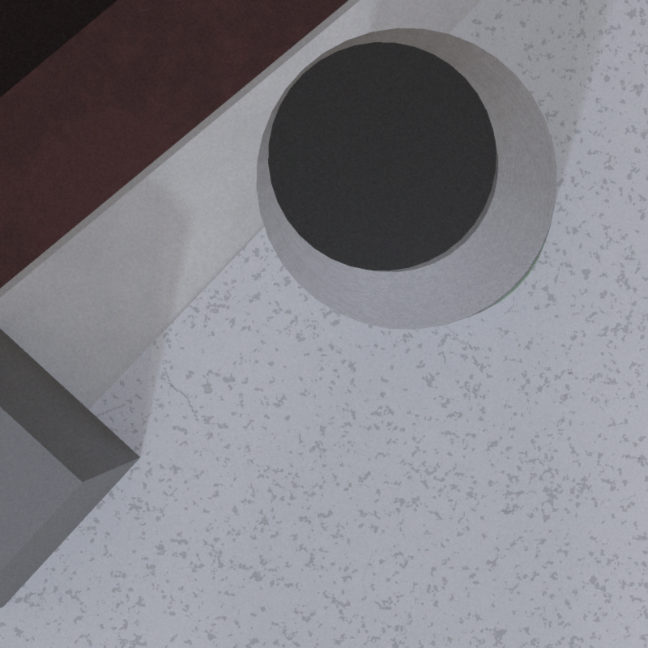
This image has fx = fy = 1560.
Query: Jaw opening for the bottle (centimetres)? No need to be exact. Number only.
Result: 5
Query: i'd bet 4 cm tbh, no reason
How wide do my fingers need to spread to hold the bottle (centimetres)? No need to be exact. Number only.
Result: 5
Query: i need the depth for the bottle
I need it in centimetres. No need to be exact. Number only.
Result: 20
